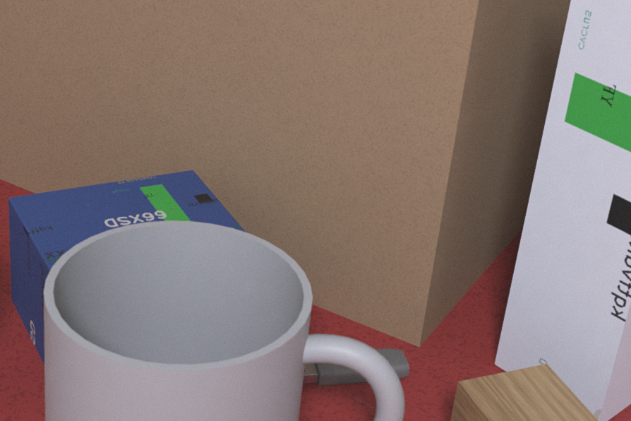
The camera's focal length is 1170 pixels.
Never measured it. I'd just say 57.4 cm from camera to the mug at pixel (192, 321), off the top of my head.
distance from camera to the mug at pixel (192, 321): 45.5 cm
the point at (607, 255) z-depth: 45.6 cm
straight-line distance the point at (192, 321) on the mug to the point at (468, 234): 14.8 cm
